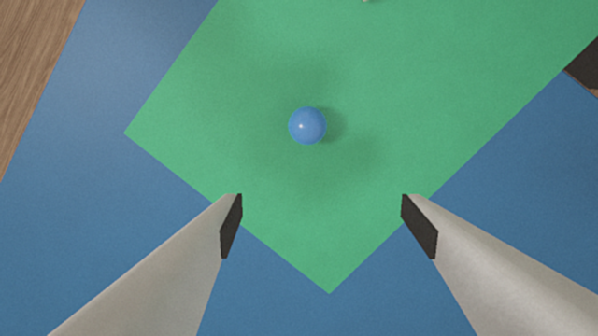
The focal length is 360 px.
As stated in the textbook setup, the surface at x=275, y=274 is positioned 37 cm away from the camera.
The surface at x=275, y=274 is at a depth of 37 cm.
